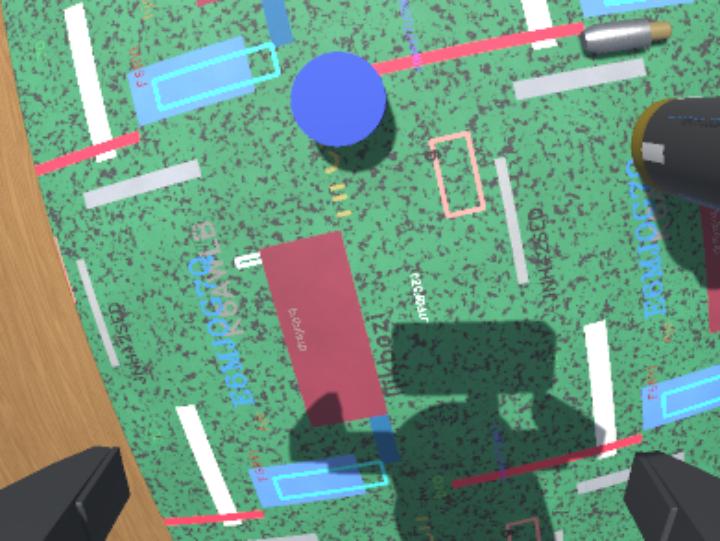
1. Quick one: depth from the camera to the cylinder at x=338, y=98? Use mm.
240 millimeters
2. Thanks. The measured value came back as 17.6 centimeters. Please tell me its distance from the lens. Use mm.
176 millimeters
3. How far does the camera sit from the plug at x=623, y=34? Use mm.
182 millimeters
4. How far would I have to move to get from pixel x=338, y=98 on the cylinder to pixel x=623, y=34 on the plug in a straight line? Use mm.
103 millimeters
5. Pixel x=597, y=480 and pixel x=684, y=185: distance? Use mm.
140 millimeters
